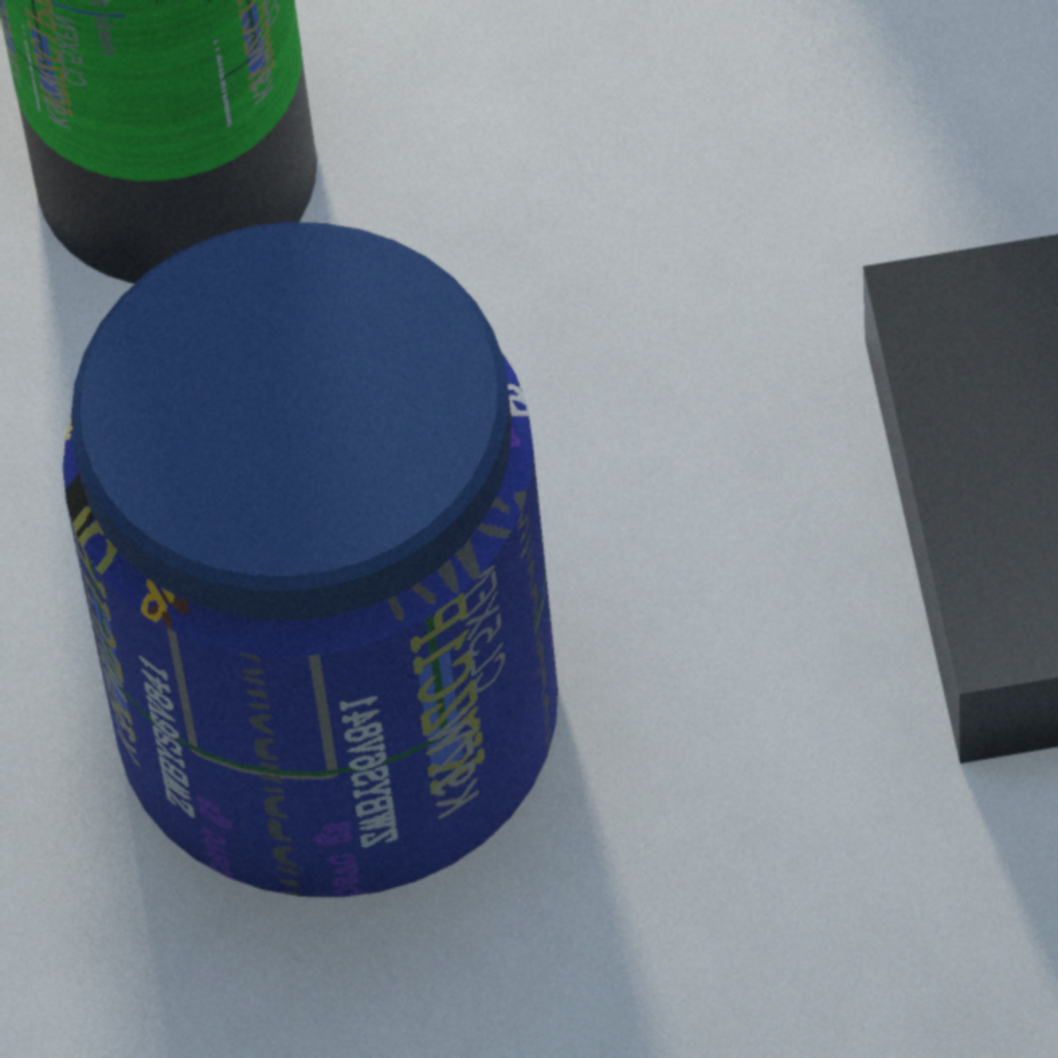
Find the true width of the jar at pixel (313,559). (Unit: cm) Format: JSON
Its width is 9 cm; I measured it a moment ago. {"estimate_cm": 9}
